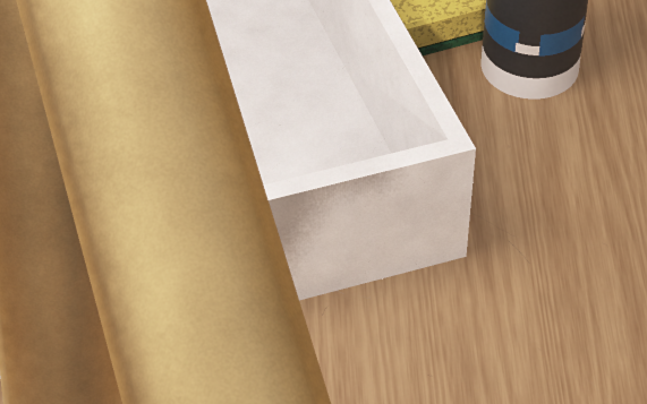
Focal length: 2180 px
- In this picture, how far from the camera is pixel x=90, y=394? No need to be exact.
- 0.76 m
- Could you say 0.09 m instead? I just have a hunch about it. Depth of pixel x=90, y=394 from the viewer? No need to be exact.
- 0.76 m
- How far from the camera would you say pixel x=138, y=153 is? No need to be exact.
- 0.5 m
